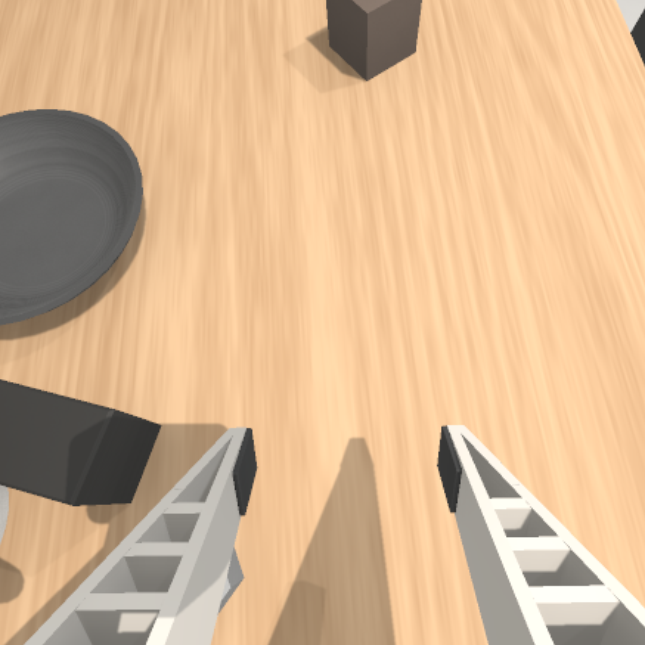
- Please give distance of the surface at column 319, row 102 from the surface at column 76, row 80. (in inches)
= 5.4
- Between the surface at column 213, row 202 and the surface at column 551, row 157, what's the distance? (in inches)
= 6.5
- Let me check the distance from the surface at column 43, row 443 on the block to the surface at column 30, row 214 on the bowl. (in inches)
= 5
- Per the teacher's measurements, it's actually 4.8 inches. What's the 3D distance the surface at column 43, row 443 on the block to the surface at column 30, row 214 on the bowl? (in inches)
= 4.8
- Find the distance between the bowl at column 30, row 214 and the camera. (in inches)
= 8.1
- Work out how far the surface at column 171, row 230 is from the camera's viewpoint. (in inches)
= 7.9
